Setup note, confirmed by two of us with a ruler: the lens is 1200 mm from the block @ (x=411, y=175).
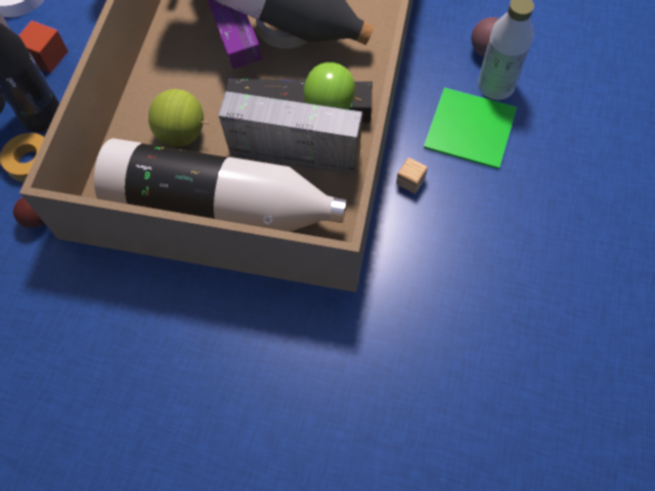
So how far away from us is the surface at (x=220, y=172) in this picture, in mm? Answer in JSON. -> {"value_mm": 1113}
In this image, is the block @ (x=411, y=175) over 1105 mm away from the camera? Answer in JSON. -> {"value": true}
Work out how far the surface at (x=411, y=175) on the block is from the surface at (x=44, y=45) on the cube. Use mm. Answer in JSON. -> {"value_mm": 751}
